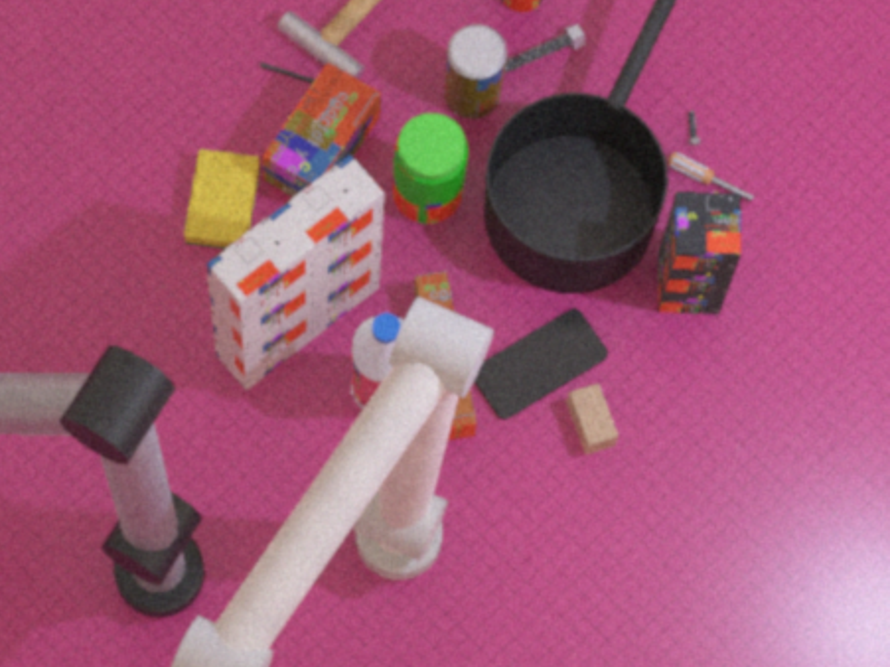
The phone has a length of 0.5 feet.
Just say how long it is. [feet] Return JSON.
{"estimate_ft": 0.5}

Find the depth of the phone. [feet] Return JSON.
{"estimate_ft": 11.4}

